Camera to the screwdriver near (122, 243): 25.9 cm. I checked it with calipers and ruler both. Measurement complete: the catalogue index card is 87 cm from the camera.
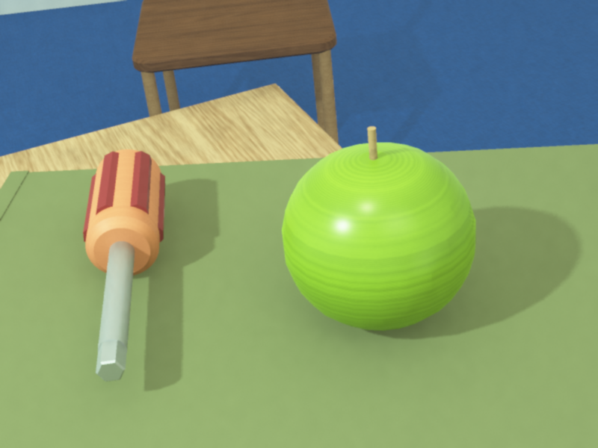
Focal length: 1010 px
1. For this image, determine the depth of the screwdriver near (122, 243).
25.9 cm.
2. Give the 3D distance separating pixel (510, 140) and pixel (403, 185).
~177.5 cm.
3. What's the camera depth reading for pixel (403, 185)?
~21.9 cm.
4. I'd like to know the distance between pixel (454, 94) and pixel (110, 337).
~196.4 cm.
